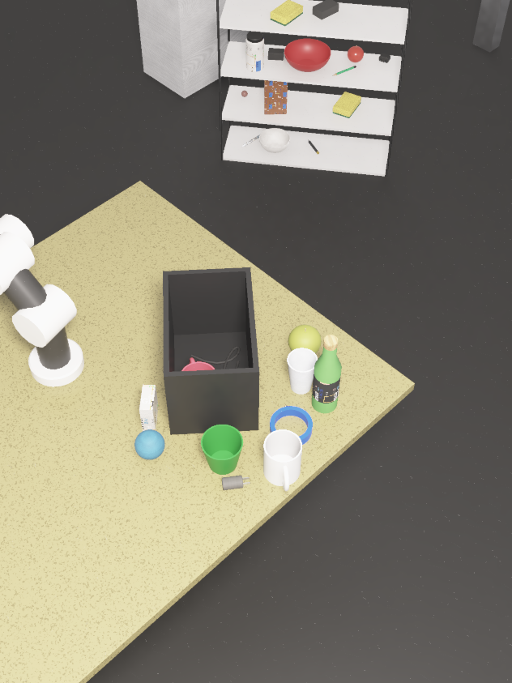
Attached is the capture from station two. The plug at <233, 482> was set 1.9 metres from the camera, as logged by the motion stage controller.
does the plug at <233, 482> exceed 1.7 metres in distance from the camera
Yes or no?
Yes.
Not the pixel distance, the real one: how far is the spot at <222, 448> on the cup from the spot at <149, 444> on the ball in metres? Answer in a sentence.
It comes to 0.16 metres.
